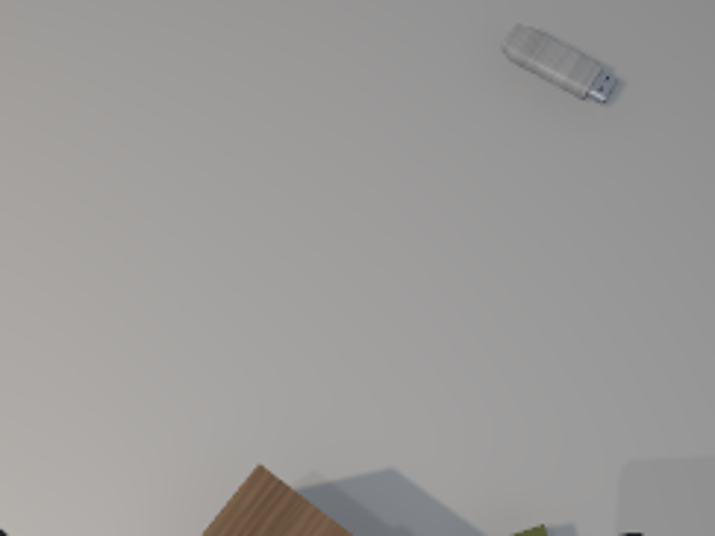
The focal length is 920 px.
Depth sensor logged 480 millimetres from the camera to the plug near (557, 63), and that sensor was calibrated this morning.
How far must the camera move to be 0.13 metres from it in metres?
0.35
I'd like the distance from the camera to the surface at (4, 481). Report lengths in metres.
0.407
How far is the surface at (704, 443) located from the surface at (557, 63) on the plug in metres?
0.212
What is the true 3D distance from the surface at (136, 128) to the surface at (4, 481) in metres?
0.196
